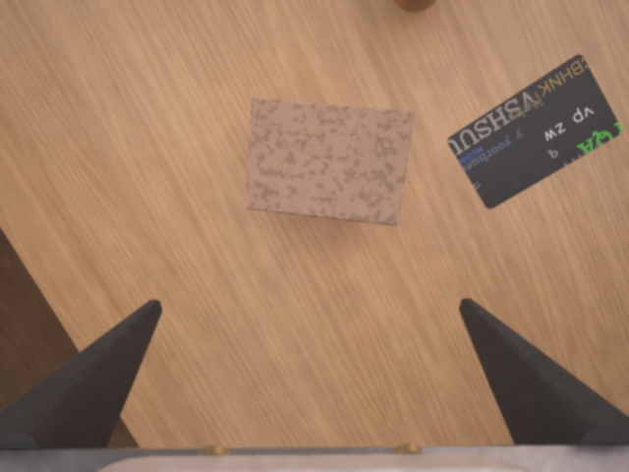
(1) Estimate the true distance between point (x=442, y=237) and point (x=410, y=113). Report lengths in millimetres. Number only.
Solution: 105
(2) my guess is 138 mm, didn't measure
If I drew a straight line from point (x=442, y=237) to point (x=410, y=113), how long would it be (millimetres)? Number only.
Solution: 105
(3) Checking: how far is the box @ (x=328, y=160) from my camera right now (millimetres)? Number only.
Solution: 144
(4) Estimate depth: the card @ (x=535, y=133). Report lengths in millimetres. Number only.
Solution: 196
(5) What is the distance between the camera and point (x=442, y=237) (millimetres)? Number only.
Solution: 215
